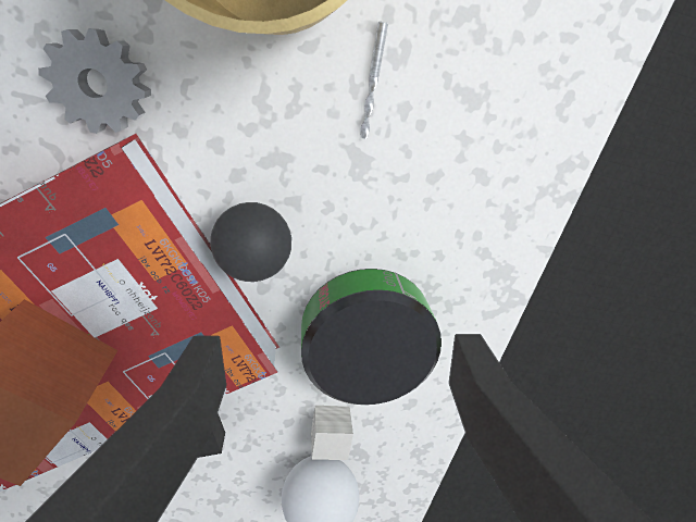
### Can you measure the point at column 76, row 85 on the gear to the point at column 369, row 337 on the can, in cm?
19.5 cm

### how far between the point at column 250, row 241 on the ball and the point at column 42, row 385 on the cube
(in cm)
11.8 cm

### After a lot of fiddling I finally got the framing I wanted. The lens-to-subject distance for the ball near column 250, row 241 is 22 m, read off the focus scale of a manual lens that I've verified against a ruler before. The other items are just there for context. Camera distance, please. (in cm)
About 22.1 cm, going by the photo. Is 22 m a typo?

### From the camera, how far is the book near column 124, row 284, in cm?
24.1 cm

